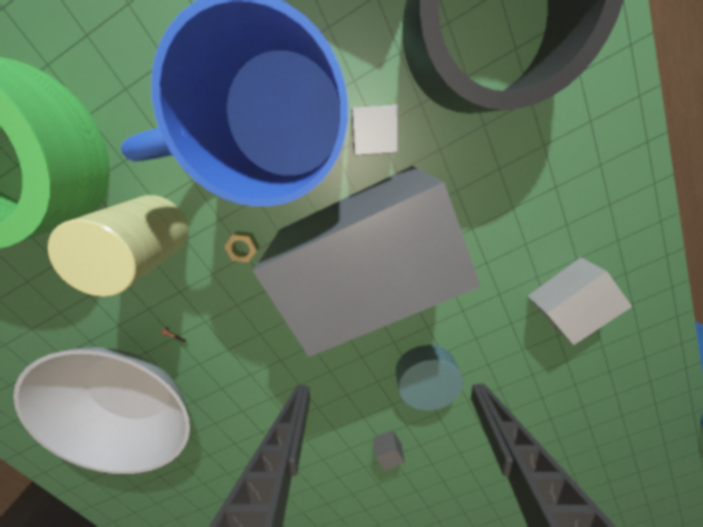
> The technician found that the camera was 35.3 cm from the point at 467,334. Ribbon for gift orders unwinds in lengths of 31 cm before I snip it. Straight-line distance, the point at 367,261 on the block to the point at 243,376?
24.2 cm
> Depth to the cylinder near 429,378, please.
34.1 cm
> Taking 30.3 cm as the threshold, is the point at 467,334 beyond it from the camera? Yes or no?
Yes
